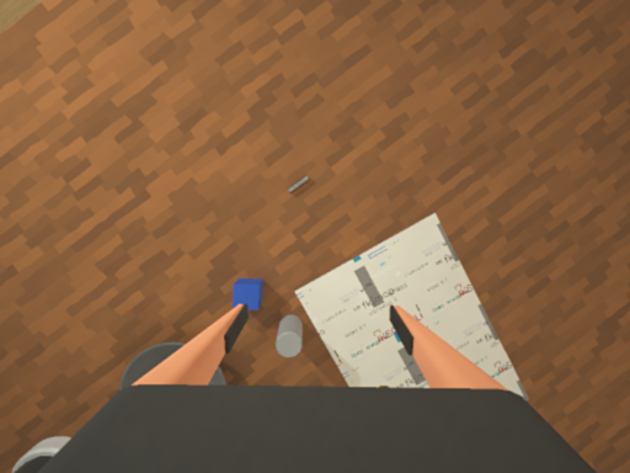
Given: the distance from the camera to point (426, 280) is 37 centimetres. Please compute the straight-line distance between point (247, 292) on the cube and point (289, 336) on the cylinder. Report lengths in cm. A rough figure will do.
~7 centimetres

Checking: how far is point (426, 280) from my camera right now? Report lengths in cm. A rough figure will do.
37 centimetres

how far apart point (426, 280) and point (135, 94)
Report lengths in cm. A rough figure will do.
~45 centimetres

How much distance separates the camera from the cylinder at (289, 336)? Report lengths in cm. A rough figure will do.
~31 centimetres

